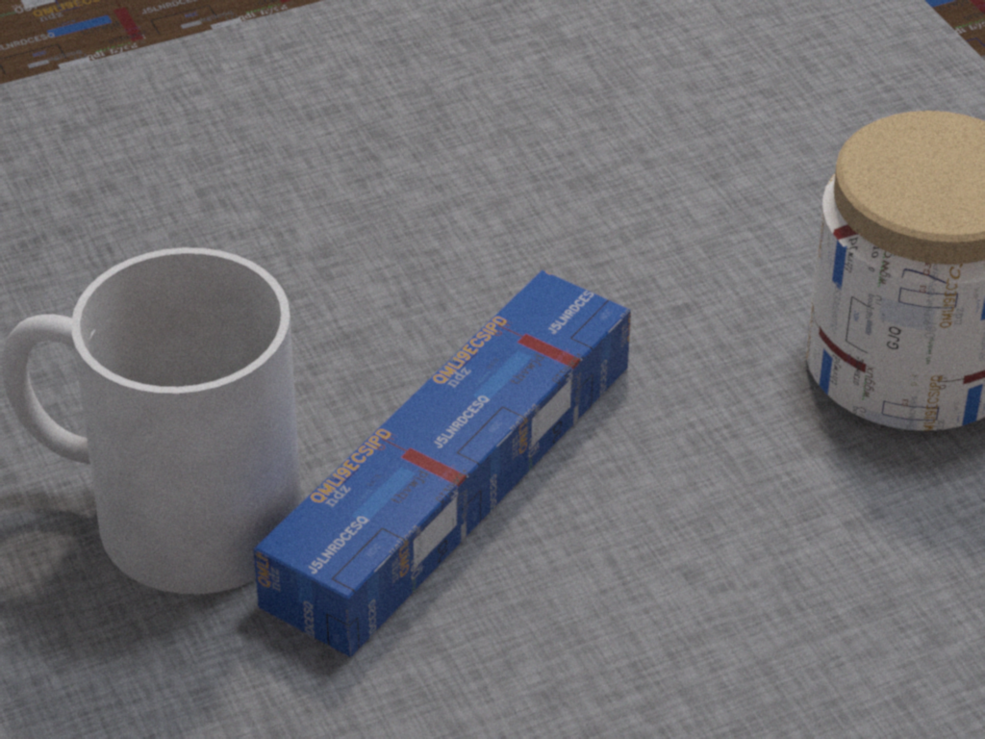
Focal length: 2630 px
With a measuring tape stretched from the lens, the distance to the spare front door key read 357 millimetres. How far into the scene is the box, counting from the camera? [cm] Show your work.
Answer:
True size ≈ 5.3 cm
Edges: (395, 412), (494, 506)
Size in the image = √((494 − 395)² + (506 − 412)²) = 137 px
Distance = focal length × true size ÷ size in the image = 2630 × 5.3 ÷ 137 = 101.7 cm
